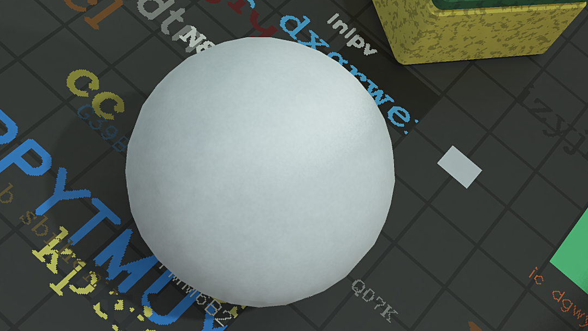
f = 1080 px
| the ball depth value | 23.6 cm |
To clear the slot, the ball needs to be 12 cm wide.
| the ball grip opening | 6.4 cm |
